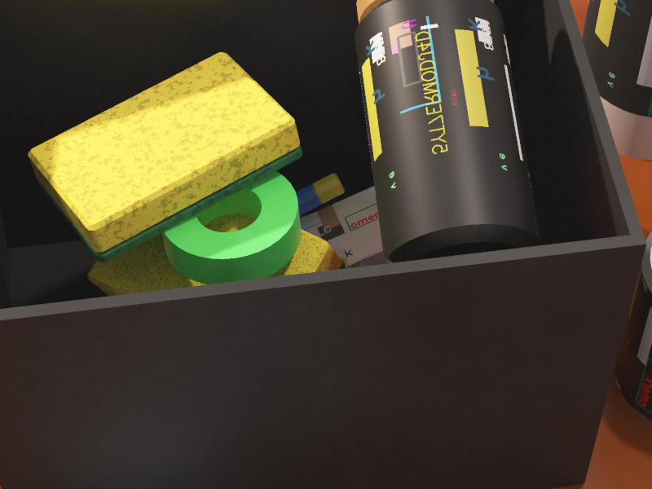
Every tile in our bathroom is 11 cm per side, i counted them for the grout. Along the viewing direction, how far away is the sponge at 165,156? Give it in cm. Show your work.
Actual span ≈ 11.6 cm
Endpoints: (59, 211), (270, 97)
Apparent span = sqrt((270 - 59)^2 + (211 - 97)^2) = 240 px
Focal length ≈ 1920 px
Depth = focal length * actual span / apparent span = 1920 * 11.6 / 240 = 92.8 cm
